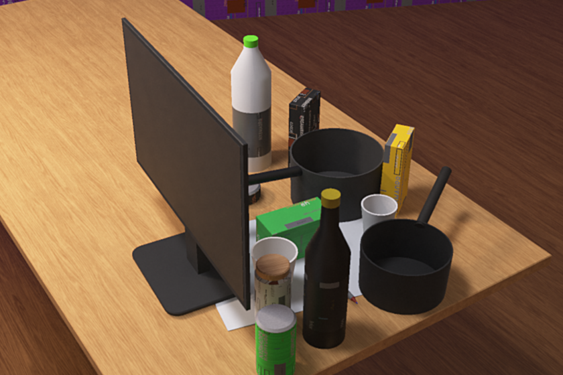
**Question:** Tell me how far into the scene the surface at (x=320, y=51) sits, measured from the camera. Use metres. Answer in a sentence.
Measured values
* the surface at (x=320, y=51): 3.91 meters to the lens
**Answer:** The camera is 3.91 meters from the surface at (x=320, y=51).

